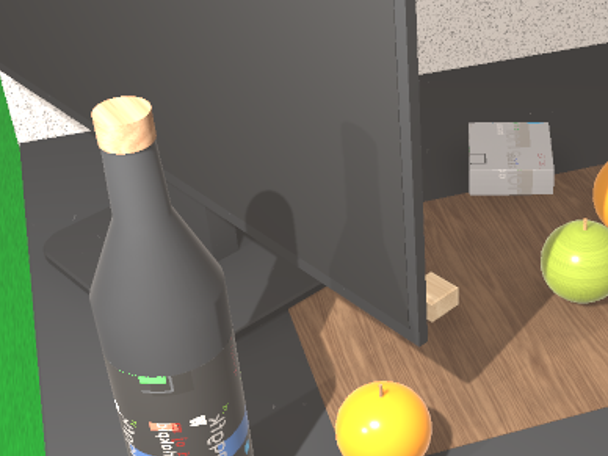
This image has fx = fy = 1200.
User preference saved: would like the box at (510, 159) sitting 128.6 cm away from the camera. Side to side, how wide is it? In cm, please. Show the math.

Distance ≈ 108.5 cm
Edge pixels: (469, 159), (552, 159)
Size in the image = 552 − 469 = 83 px
Actual size = distance × size in the image ÷ focal length = 108.5 × 83 ÷ 1200 = 7.5 cm
